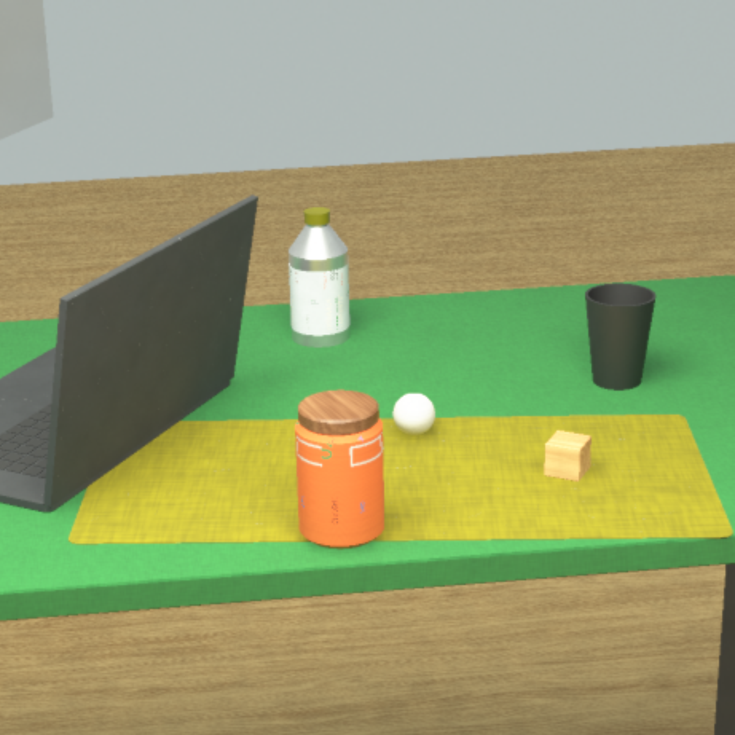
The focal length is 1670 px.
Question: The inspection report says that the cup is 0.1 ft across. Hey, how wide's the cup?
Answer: 0.1 ft.

